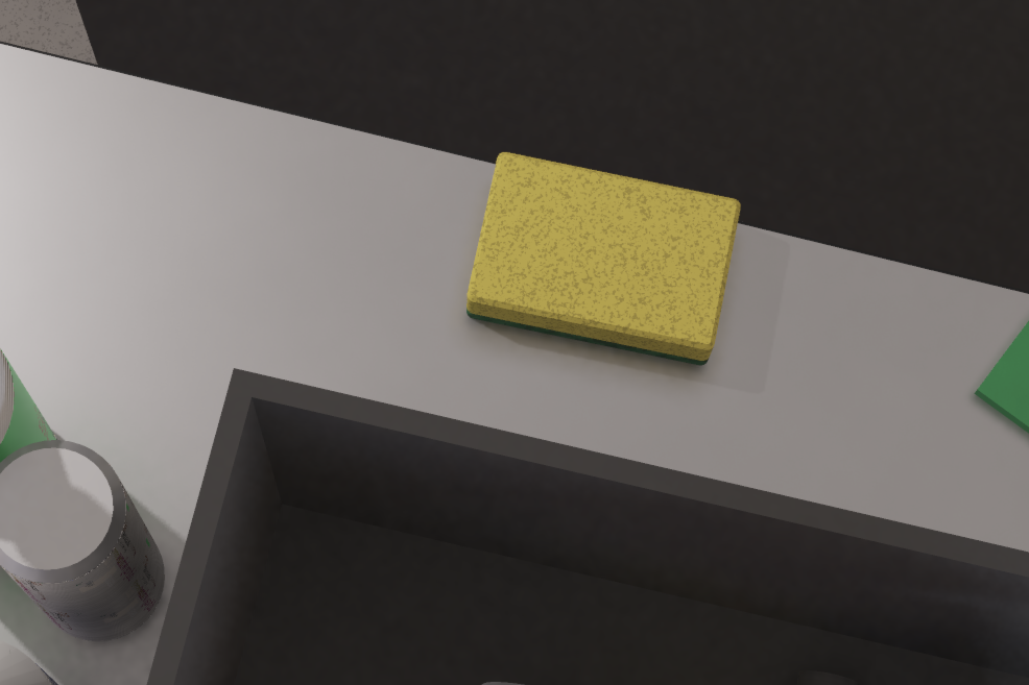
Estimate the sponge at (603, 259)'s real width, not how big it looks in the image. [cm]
around 7.3 cm
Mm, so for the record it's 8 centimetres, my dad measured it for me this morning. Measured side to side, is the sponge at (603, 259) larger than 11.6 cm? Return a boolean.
false
